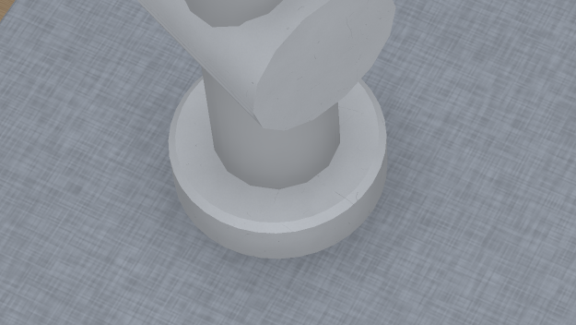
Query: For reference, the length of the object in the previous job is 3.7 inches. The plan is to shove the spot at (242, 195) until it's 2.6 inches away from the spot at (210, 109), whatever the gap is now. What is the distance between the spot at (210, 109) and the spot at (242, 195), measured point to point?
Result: As the crow flies, the spot at (210, 109) to the spot at (242, 195) is 2.1 inches.
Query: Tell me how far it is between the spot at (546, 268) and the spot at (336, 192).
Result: The distance from the spot at (546, 268) to the spot at (336, 192) is 4.6 inches.
